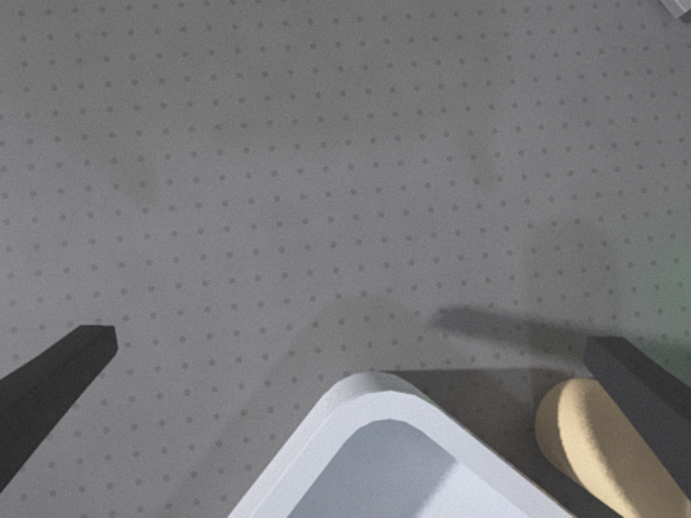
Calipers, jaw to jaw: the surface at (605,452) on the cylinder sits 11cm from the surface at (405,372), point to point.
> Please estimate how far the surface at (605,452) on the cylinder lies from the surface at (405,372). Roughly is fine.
11cm
